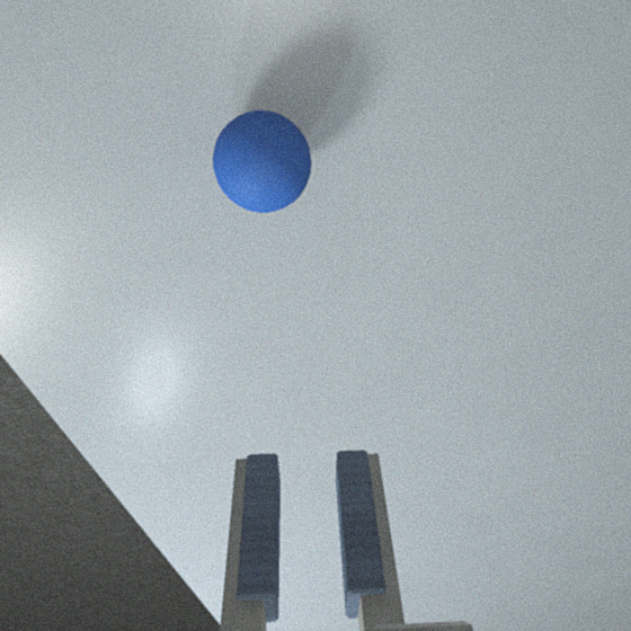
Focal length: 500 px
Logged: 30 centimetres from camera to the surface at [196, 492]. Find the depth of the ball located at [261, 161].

14 centimetres

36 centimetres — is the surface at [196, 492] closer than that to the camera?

Yep

